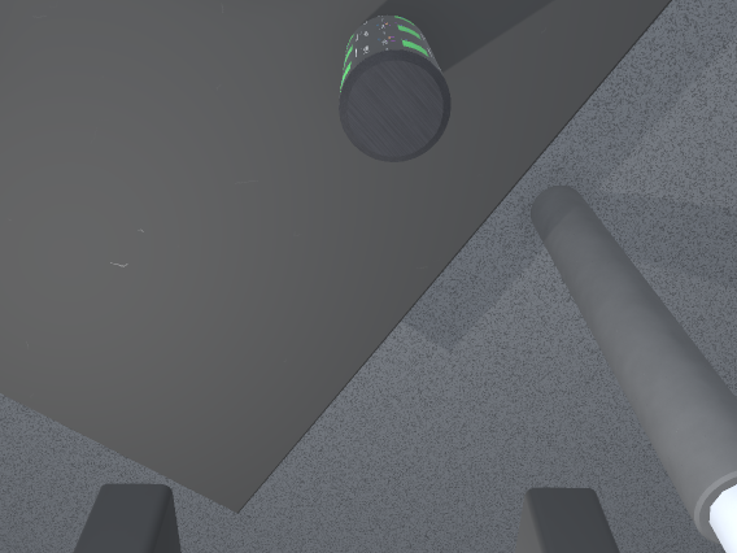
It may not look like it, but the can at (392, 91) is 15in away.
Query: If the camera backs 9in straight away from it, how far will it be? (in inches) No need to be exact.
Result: 24
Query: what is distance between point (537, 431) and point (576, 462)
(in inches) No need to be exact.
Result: 5
